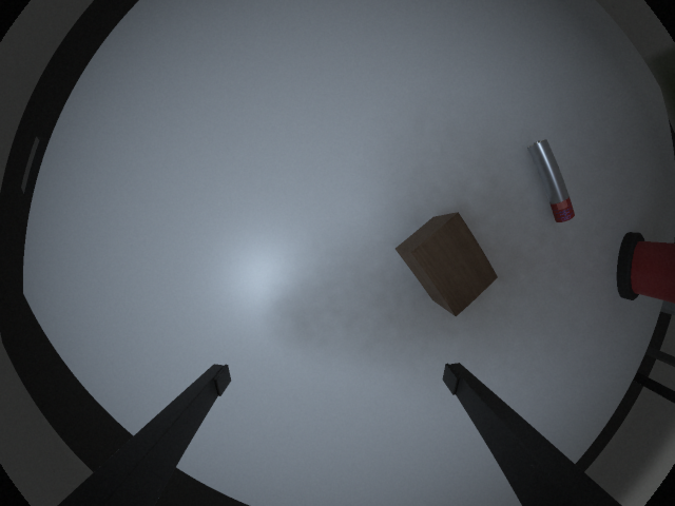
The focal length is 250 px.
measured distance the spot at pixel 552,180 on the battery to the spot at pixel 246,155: 24.3 cm
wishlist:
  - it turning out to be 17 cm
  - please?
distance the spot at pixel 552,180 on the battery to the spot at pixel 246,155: 24.3 cm
